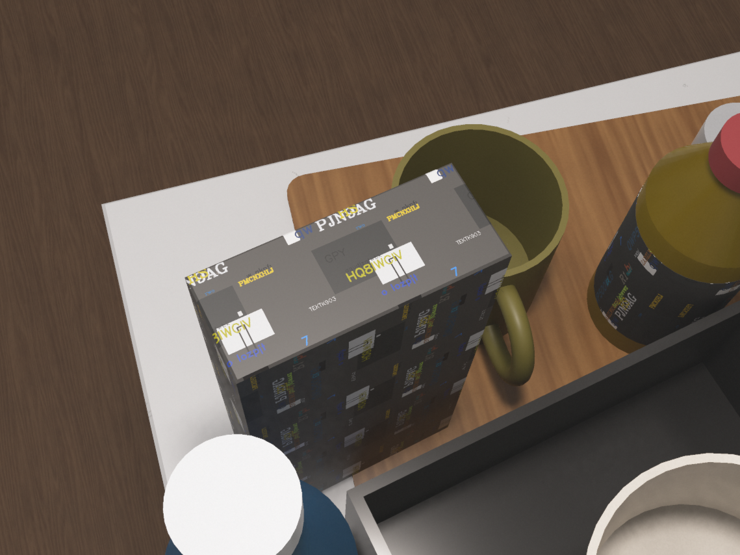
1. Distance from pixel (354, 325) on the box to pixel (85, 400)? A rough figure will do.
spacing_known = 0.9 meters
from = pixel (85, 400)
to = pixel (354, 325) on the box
0.9 meters
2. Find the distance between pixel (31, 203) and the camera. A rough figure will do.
1.17 meters
